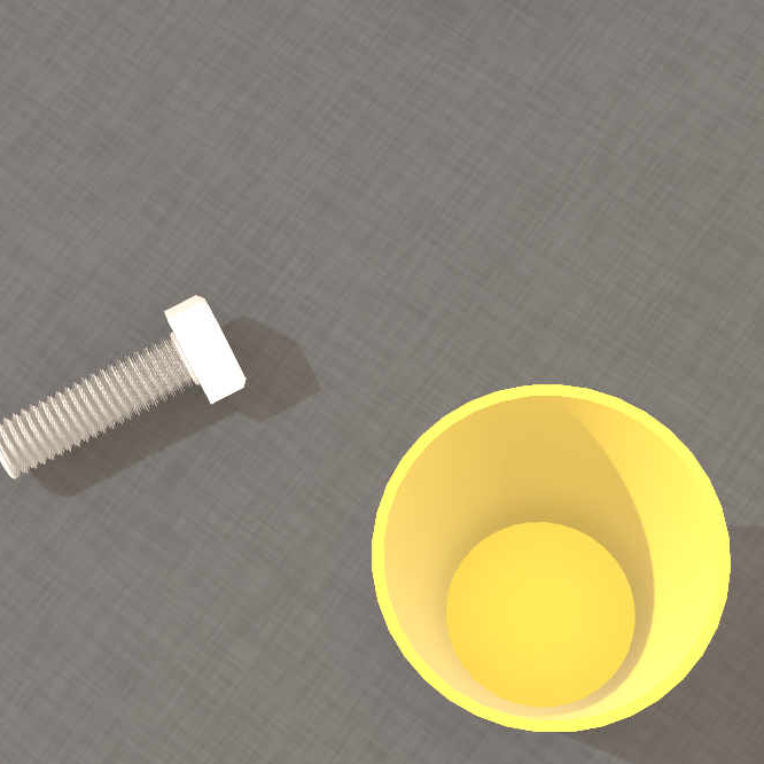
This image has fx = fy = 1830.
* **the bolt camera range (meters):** 0.592
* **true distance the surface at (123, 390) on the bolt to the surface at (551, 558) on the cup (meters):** 0.146
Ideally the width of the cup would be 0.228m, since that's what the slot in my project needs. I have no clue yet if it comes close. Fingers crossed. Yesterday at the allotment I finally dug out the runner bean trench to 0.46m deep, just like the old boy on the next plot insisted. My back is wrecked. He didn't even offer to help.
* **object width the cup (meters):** 0.091
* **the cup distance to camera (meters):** 0.577
